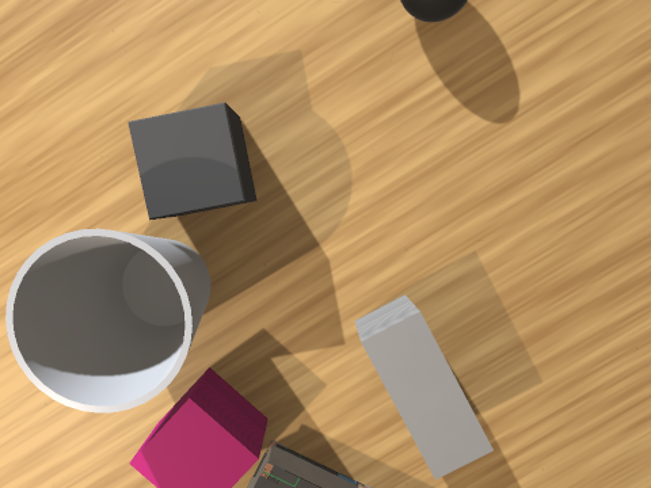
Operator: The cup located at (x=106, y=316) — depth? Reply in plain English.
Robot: 276 millimetres or so.
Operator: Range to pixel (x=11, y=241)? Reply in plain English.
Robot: It's roughly 299 millimetres from the lens.
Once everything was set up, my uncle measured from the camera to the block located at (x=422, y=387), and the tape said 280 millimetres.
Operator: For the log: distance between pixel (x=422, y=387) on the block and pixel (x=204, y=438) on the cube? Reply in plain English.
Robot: I get 124 millimetres.
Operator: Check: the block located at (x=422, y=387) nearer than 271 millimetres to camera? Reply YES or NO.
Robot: NO
